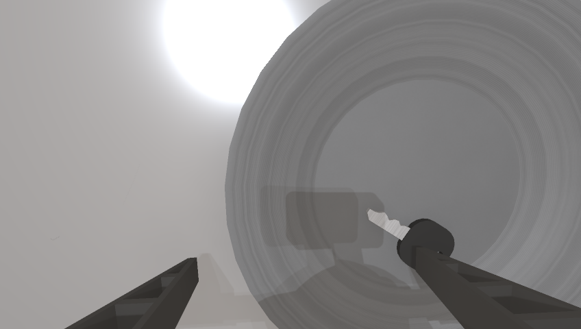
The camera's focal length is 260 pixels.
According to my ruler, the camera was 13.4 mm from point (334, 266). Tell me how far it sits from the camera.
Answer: Roughly 13.4 centimetres. The 13.4 mm figure must have the wrong number or unit.
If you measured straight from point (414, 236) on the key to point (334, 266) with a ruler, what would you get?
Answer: 4.5 centimetres.
